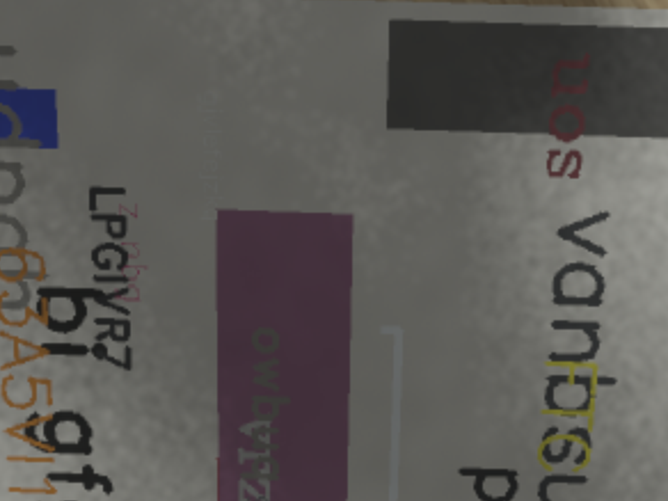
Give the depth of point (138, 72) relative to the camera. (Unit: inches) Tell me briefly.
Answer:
Estimated at 6.9 in.
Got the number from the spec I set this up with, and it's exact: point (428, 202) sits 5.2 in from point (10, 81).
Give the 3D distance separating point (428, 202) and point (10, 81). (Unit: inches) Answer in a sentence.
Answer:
That's given as 5.2 in.
